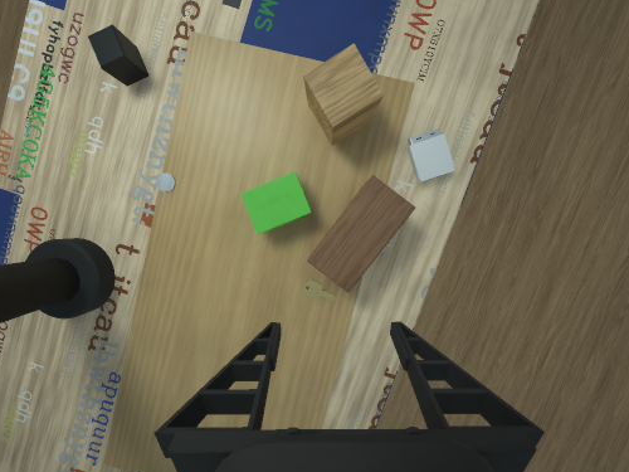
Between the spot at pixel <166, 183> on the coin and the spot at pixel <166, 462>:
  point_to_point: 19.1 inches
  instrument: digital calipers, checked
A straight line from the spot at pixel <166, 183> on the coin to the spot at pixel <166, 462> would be 19.1 inches long.
